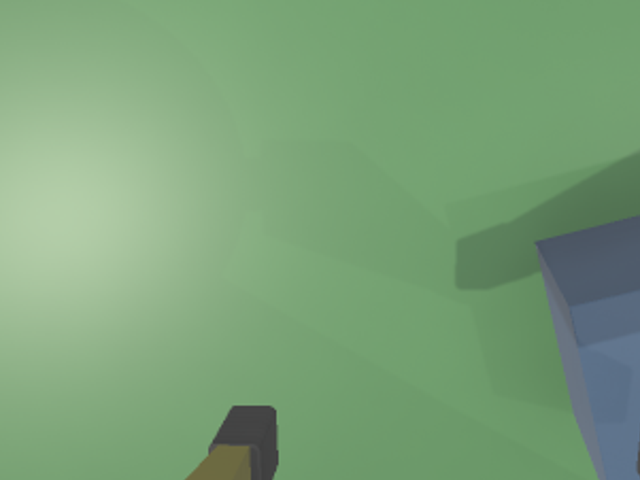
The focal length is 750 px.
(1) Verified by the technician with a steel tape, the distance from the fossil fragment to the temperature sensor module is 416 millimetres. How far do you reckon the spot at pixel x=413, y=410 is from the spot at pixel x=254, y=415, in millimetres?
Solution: Around 99 millimetres
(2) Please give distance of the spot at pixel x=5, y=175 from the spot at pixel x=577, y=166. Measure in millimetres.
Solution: Around 171 millimetres
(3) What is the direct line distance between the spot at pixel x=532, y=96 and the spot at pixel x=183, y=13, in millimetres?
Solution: Around 101 millimetres
